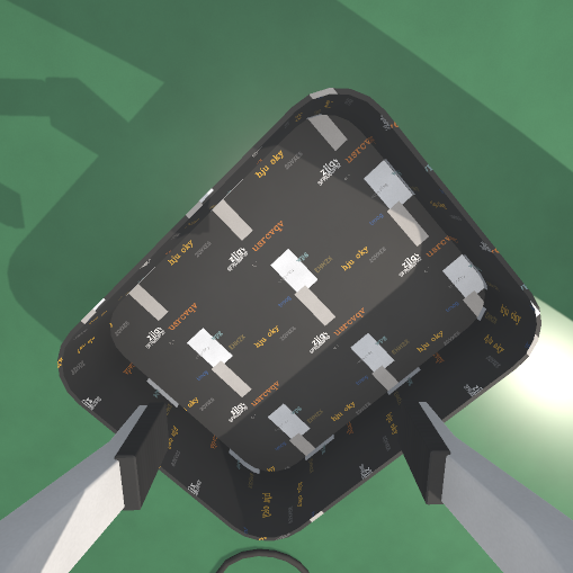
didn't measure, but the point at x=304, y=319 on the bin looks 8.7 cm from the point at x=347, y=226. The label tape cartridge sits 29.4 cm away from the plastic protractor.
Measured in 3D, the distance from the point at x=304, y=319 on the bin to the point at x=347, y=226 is 7.1 cm.
